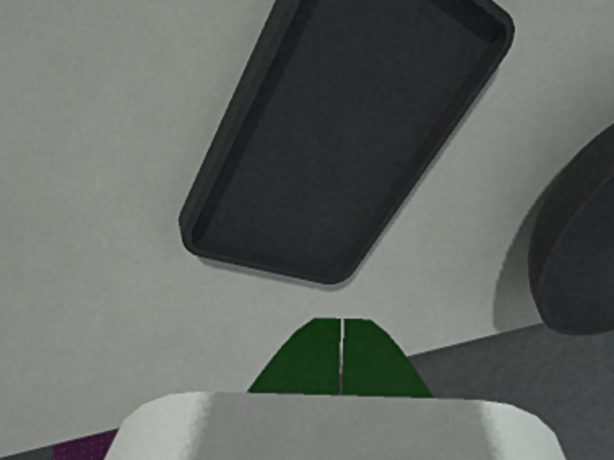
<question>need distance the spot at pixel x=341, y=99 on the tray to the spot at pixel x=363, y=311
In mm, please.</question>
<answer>Approximately 123 mm</answer>
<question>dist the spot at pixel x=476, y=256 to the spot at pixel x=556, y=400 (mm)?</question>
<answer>Approximately 2552 mm</answer>
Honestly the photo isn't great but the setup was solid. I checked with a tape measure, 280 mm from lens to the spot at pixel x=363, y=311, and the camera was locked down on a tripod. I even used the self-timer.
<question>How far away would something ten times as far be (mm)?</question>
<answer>2800 mm</answer>
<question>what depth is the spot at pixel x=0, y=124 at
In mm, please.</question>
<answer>Approximately 173 mm</answer>
